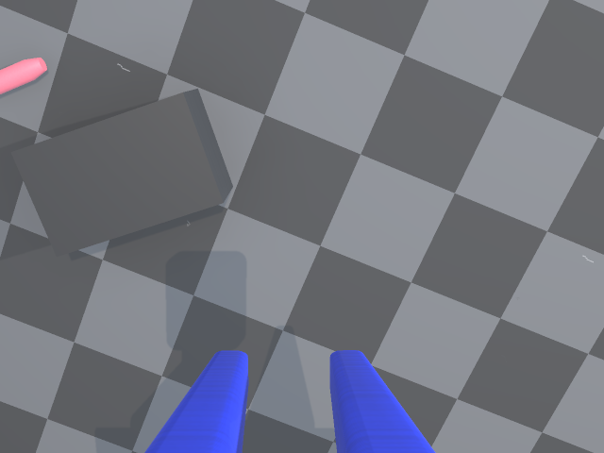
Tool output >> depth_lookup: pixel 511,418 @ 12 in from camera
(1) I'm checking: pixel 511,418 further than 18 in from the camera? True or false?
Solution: False
